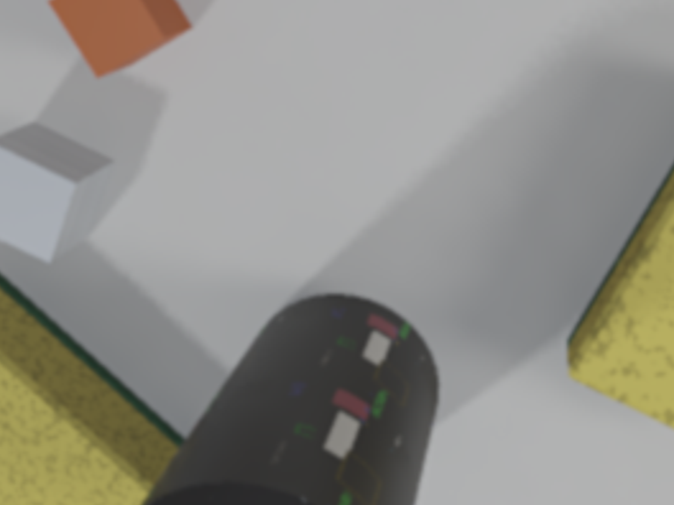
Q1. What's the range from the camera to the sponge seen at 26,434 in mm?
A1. About 324 millimetres.

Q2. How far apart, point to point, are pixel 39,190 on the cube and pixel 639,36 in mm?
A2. About 182 millimetres.

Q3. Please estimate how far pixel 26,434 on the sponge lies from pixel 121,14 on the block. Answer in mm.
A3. About 139 millimetres.

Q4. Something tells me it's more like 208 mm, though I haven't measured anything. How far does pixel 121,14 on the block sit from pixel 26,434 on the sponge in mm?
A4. About 139 millimetres.

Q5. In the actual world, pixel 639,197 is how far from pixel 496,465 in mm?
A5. About 106 millimetres.

